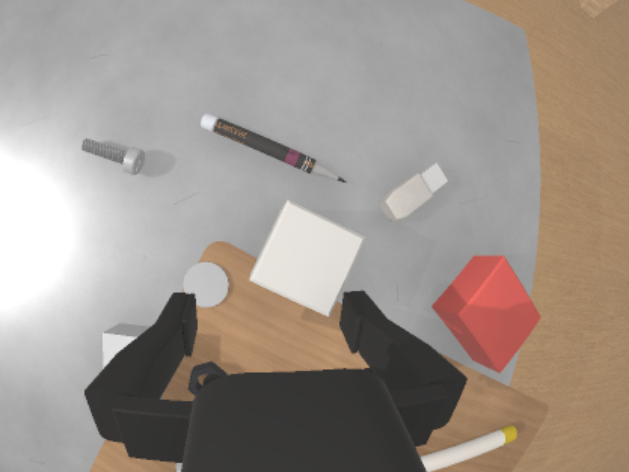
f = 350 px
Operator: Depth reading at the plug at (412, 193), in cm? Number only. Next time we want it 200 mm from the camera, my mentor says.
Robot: 18.8
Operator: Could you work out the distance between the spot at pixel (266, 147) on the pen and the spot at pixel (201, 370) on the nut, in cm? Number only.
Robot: 12.5
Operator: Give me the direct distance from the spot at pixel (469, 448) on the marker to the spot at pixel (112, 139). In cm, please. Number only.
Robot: 30.9
